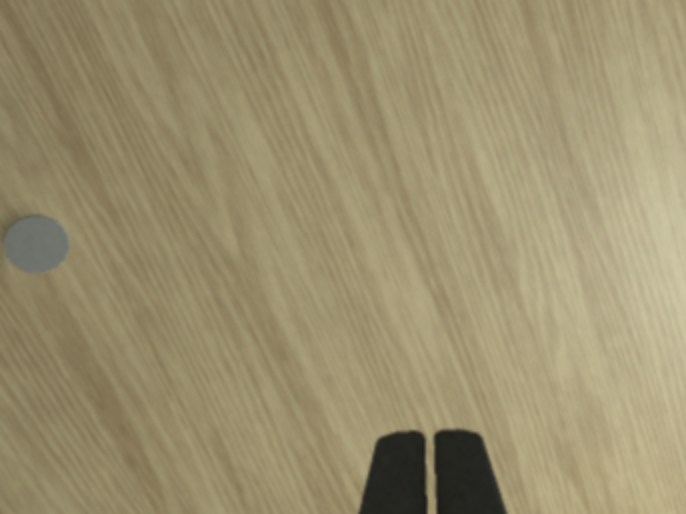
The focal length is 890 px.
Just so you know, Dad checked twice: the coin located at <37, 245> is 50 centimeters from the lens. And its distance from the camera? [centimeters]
Based on your figure, 50 centimeters.
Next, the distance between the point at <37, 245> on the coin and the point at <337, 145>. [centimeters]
17.1 centimeters
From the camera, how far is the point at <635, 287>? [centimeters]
The depth is 59.5 centimeters.
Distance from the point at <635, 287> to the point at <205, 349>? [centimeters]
Straight line: 28.6 centimeters.
